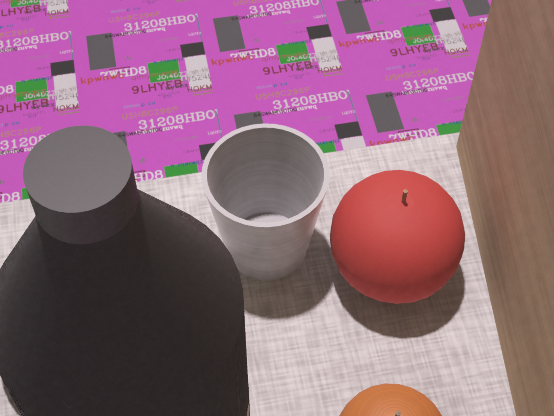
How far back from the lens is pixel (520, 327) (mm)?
546

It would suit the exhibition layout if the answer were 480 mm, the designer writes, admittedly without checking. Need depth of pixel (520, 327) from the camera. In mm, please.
546

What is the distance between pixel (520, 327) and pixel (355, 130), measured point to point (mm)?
936

